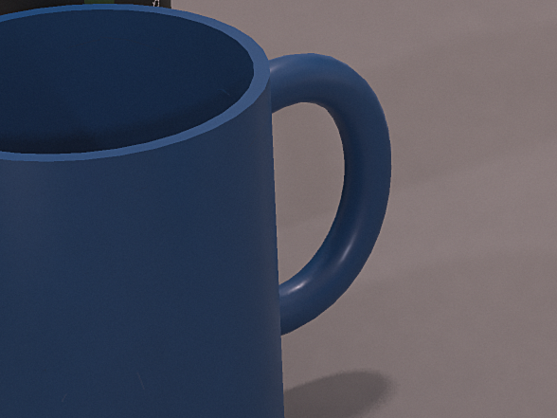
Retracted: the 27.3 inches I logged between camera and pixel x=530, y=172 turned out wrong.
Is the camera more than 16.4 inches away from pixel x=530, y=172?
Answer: yes
